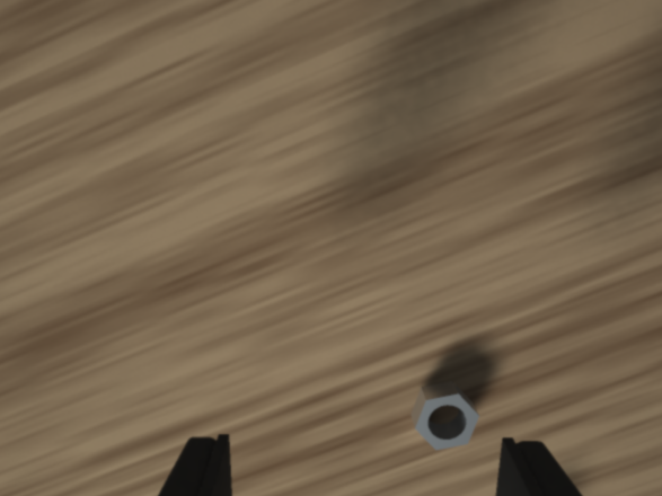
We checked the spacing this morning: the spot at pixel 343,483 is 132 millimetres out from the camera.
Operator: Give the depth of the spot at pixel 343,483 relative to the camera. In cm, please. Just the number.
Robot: 13.2
